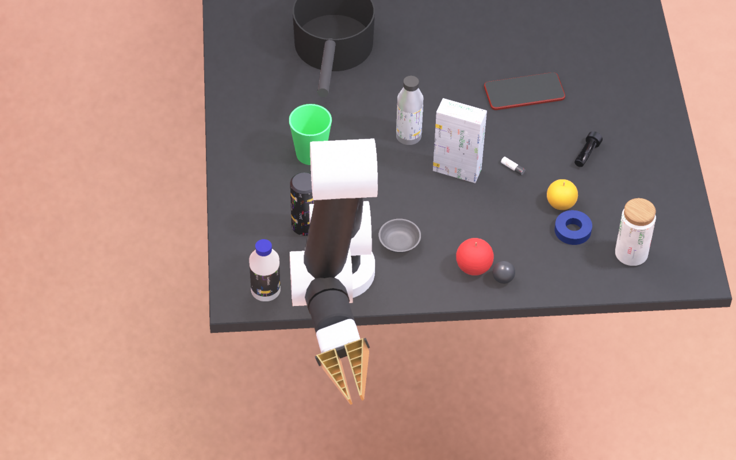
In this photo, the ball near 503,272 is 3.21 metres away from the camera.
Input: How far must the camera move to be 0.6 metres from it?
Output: 2.61 metres.
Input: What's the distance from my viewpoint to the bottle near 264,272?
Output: Around 3.14 metres.
